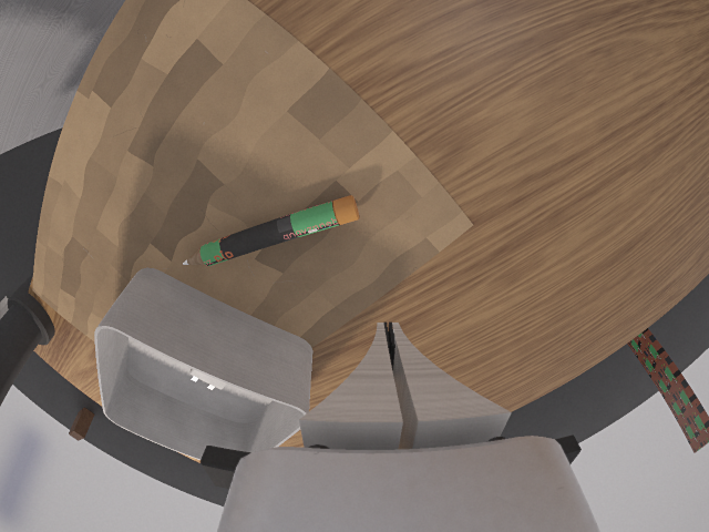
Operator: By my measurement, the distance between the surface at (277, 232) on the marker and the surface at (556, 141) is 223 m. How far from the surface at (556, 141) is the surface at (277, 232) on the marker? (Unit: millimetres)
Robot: That 223 m doesn't fit this picture. I'd estimate 223 millimetres.
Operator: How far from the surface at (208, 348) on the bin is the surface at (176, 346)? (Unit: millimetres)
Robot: About 27 millimetres
